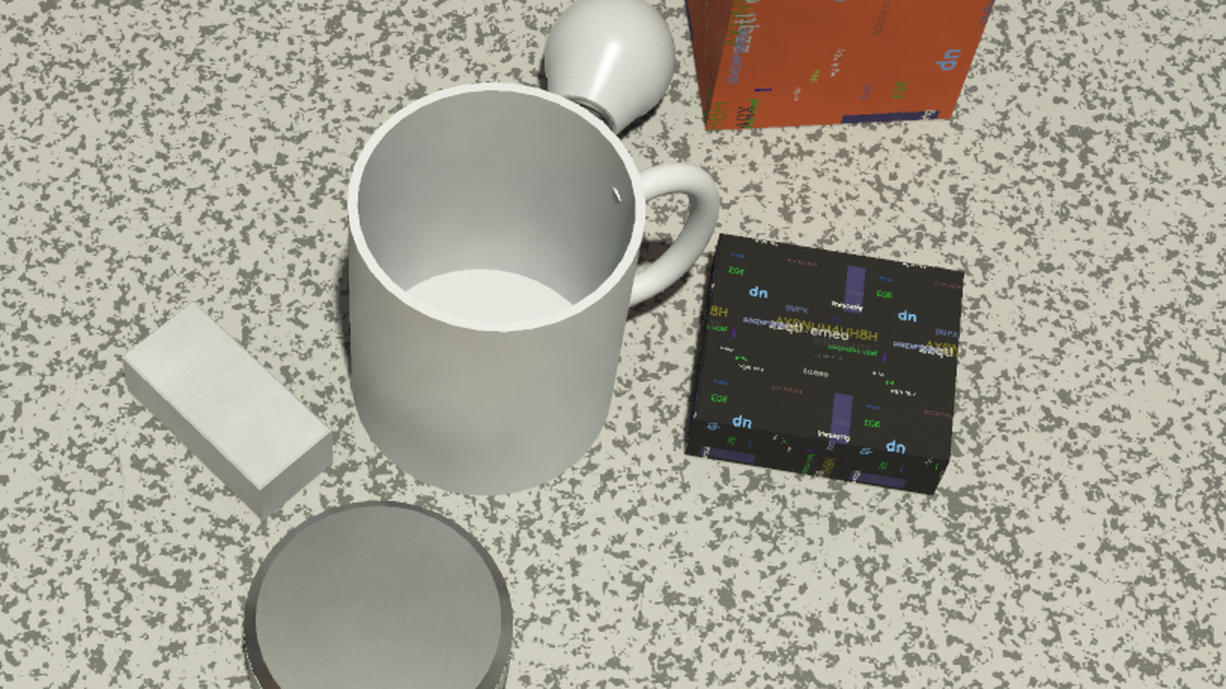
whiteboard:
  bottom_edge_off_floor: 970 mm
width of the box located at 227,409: 37 mm
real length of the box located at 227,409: 74 mm
